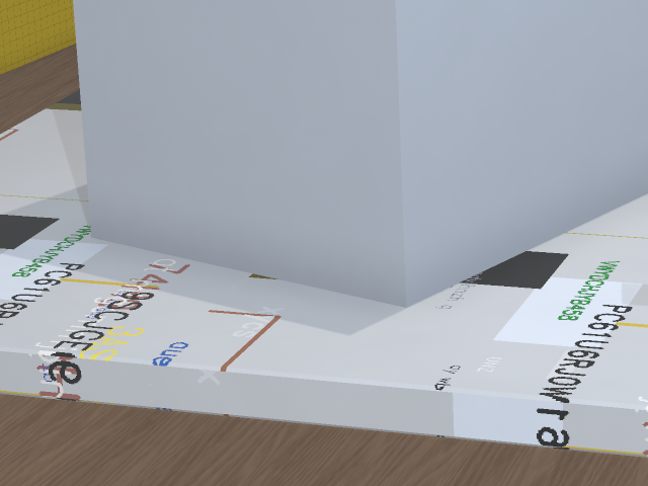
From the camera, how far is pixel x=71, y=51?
4.86 m
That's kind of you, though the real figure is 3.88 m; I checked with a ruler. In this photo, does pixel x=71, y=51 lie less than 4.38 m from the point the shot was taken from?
Yes
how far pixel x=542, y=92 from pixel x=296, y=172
0.13 m
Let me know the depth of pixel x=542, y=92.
1.18 m
